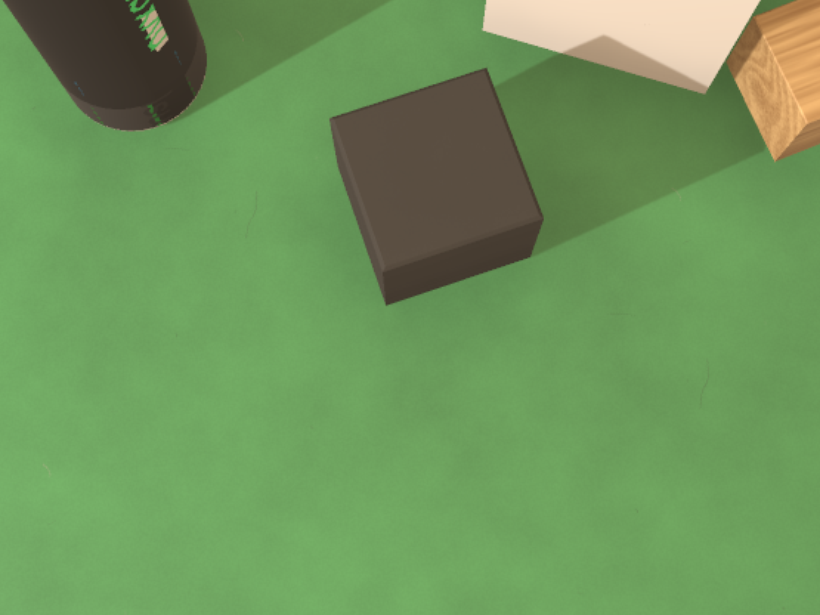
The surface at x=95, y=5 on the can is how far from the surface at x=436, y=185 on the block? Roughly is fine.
12 cm
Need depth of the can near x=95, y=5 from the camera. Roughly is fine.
39 cm
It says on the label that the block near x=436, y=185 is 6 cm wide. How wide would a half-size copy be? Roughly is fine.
3 cm
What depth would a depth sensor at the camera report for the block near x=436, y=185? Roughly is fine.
46 cm
